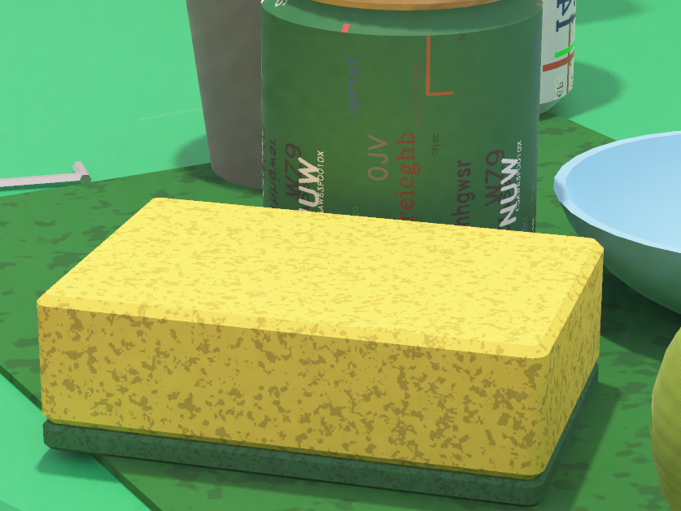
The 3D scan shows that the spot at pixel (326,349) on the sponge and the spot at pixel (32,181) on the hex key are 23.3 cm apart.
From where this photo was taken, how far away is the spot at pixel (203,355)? 49.9 cm
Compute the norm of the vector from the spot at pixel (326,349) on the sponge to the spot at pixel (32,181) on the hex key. 23.3 cm
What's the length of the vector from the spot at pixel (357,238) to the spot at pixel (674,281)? 8.1 cm
